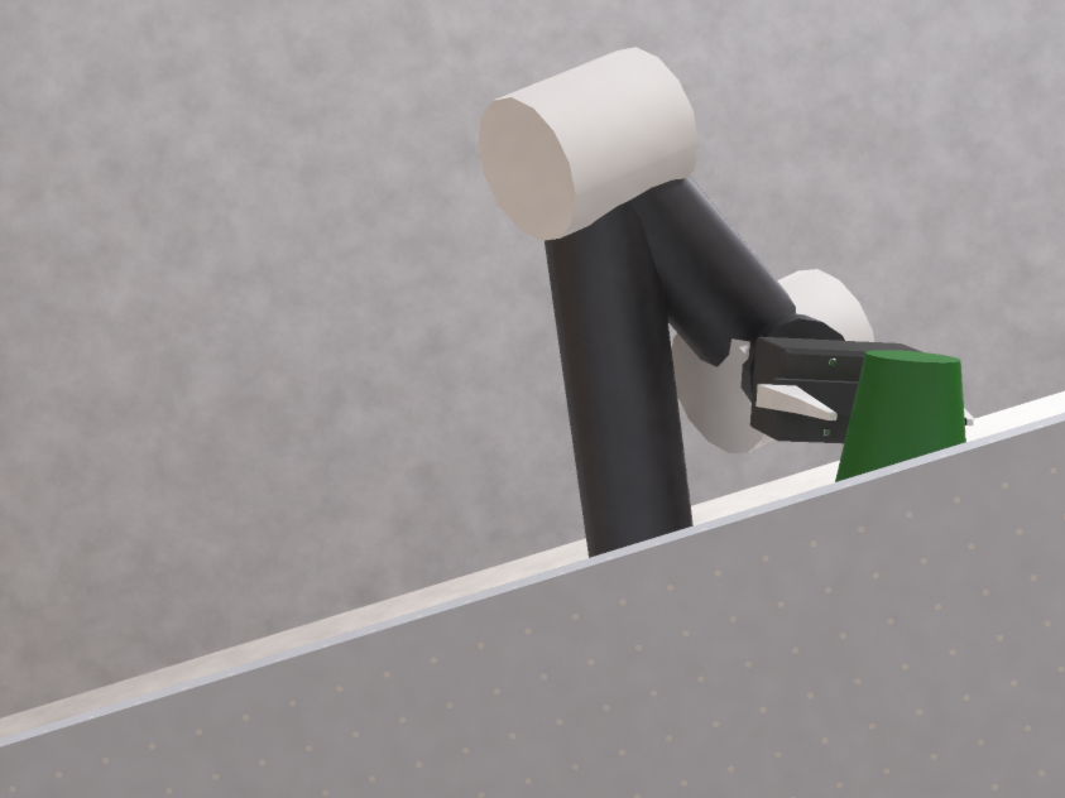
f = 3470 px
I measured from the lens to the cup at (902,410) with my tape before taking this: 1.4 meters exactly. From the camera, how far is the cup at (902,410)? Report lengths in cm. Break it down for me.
Depth = 140.0 cm, as given
No estimate is needed, so the answer is 140.0 cm.
